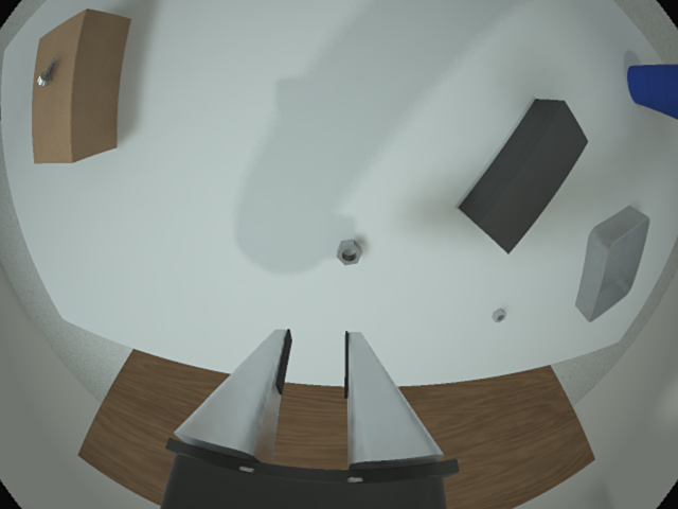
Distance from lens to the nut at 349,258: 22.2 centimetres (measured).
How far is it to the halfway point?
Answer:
Going by the figure you gave, it's 11.1 centimetres.
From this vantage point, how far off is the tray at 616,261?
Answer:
The camera is 22.4 centimetres from the tray at 616,261.
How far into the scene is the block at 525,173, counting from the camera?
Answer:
It's 14.5 centimetres away.
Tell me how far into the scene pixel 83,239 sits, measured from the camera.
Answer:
Depth: 21.7 centimetres.
